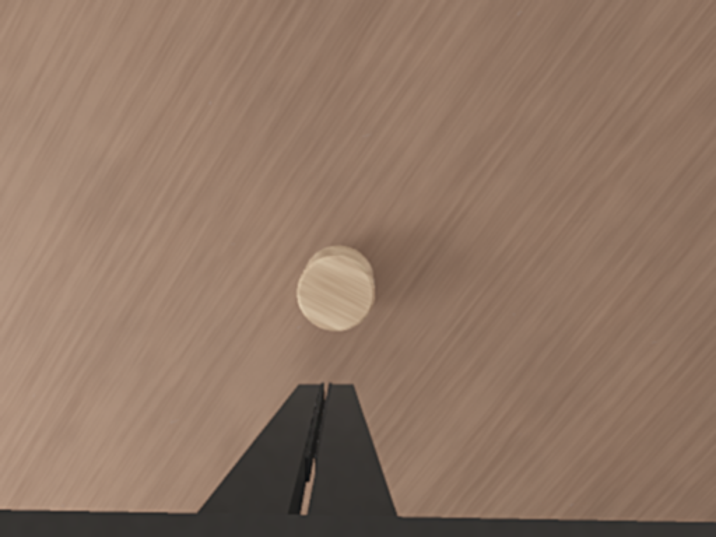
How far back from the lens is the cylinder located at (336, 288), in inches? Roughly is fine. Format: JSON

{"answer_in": 9}

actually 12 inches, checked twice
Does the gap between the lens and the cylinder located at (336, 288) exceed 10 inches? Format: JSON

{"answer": true}

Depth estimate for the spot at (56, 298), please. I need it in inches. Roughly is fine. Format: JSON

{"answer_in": 14}

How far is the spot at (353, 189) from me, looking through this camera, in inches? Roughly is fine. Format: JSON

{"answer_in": 13}

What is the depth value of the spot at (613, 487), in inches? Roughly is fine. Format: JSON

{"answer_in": 15}

